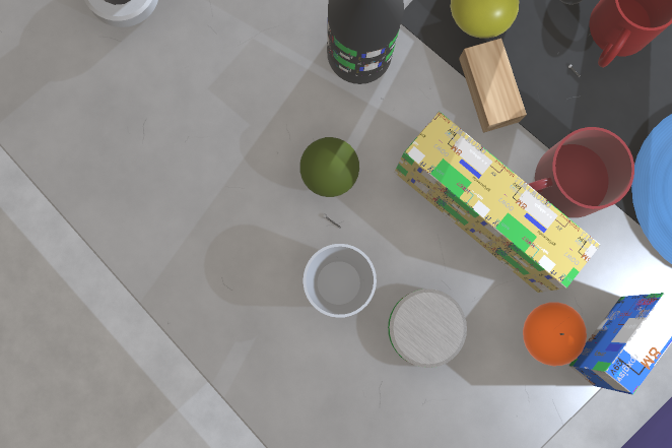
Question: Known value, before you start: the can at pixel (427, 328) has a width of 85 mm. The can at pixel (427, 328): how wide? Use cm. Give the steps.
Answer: Physical span ≈ 8.5 cm (given)
There's nothing to calculate: the width is 8.5 cm.
